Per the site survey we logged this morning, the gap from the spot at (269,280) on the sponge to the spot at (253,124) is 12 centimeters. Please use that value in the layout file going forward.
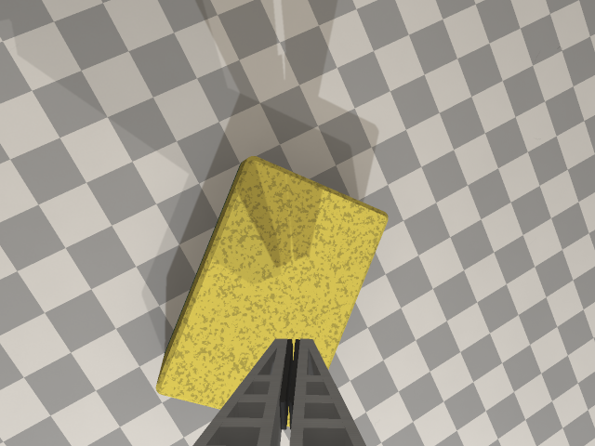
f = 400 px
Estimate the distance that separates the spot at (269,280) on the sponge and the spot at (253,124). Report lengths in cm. 12 centimeters
